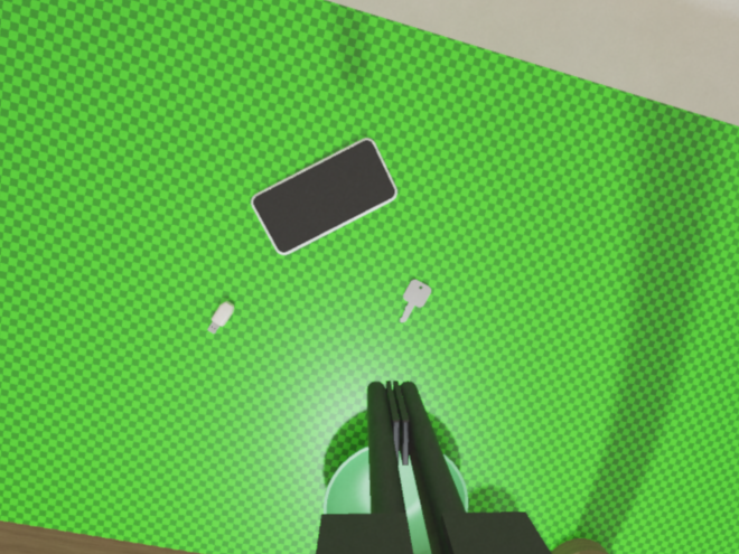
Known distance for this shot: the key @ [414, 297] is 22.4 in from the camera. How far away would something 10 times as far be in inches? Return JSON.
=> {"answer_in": 224}
